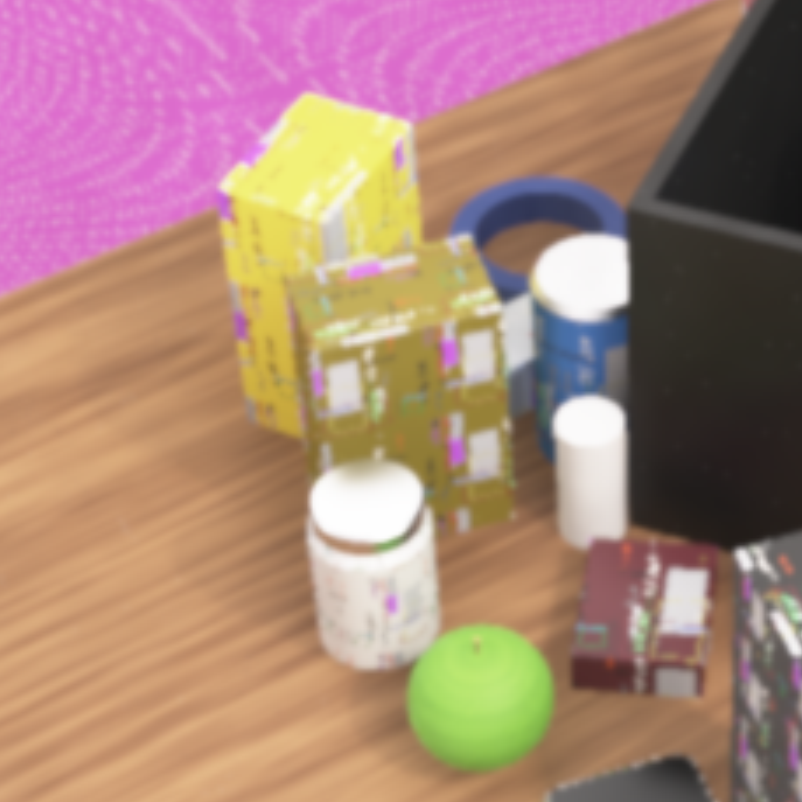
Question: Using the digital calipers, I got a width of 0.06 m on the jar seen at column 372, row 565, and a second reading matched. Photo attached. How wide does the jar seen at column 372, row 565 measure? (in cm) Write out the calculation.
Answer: Actual span ≈ 6.0 cm (your figure)
There's nothing to calculate: the width is 6.0 cm.
